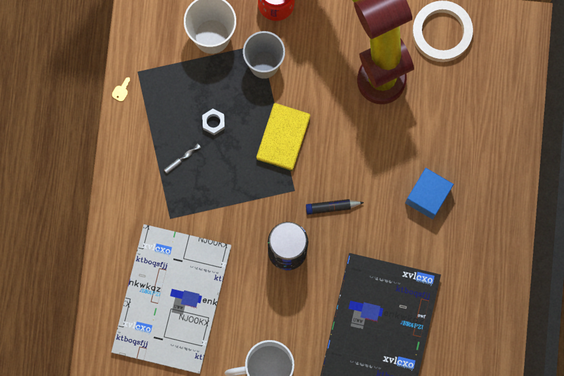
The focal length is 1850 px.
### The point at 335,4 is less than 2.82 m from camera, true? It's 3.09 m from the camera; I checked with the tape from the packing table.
nope

